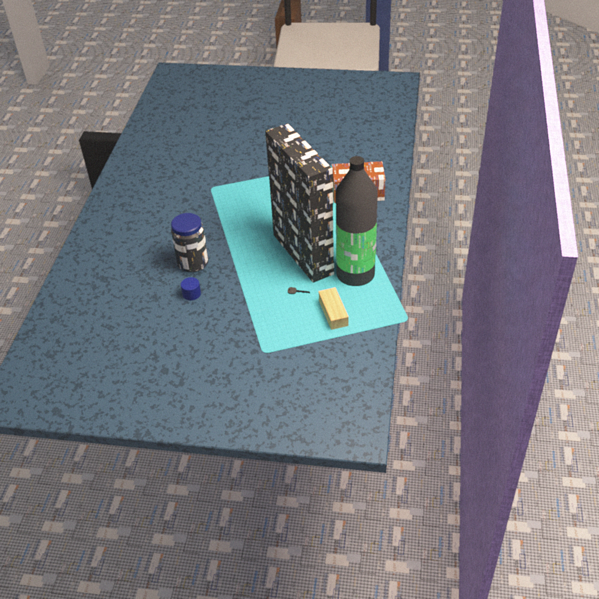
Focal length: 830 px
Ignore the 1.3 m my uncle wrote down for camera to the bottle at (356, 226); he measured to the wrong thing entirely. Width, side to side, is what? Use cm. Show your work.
Distance ≈ 175.3 cm
Endpoints: (336, 221), (376, 221)
Apparent span = 376 − 336 = 40 px
Actual span = distance × apparent span / focal length = 175.3 × 40 / 830 = 8.4 cm
